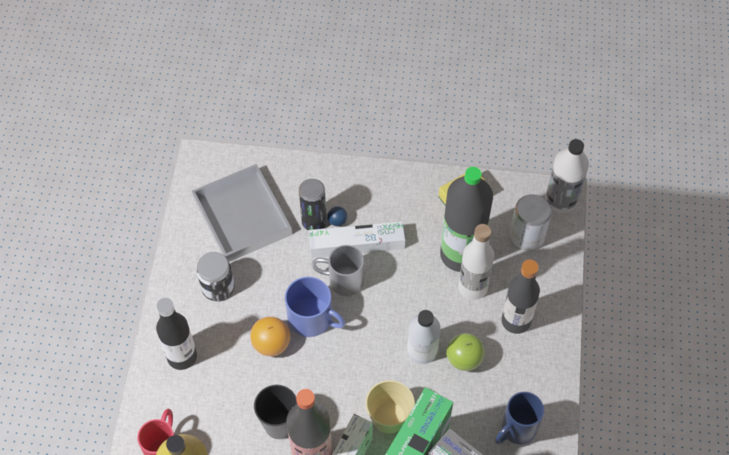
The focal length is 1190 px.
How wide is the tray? ~0.15 metres
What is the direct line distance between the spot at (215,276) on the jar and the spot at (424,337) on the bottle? ~0.43 metres
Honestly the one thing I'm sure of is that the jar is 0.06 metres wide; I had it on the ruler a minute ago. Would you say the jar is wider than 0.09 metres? no
